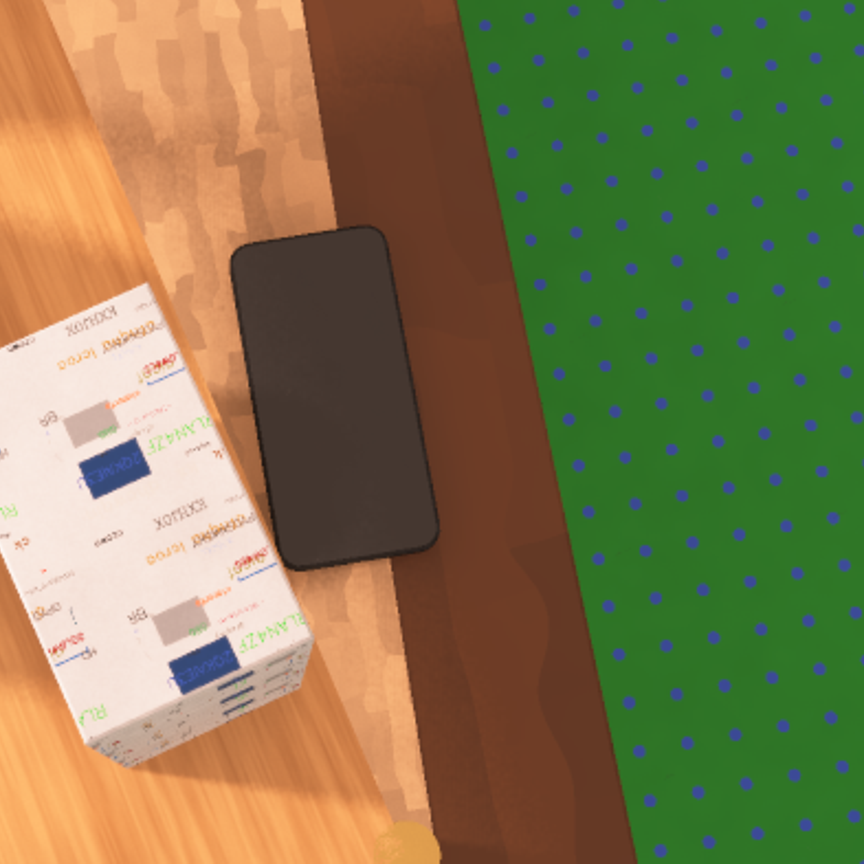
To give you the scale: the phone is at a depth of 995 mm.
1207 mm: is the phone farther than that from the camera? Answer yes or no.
no
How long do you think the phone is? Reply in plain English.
157 mm end to end.
